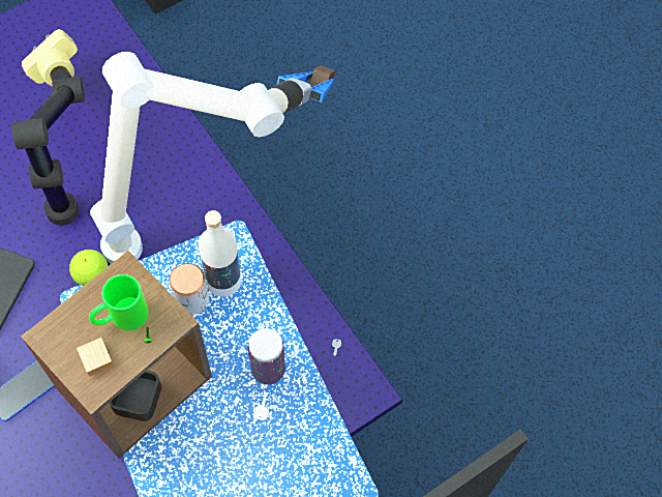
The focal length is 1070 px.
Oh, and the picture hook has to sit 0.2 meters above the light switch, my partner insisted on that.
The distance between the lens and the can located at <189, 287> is 2.2 meters.
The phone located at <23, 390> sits 2.2 meters from the camera.
